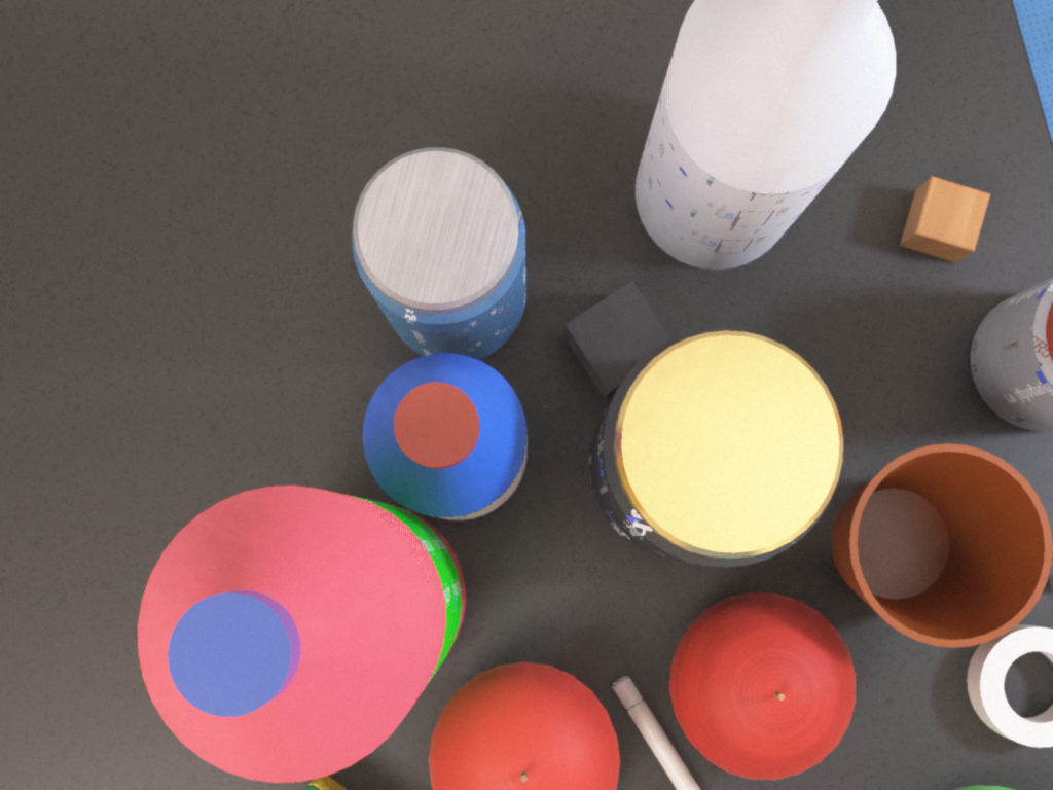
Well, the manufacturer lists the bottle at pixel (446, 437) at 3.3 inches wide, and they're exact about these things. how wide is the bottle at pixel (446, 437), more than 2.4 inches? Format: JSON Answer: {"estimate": true}
